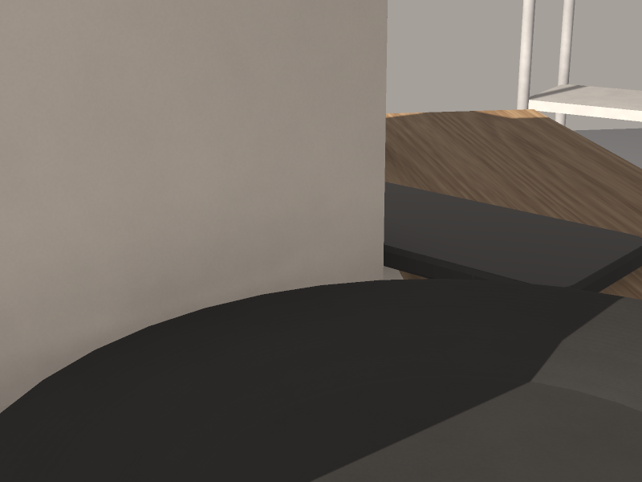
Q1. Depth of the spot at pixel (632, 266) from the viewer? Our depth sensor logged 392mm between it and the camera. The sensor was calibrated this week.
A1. 392mm.

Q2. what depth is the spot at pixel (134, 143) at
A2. 296mm.

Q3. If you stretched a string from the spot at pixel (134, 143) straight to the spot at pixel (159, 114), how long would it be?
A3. 12mm.

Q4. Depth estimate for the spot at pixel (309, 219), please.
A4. 349mm.

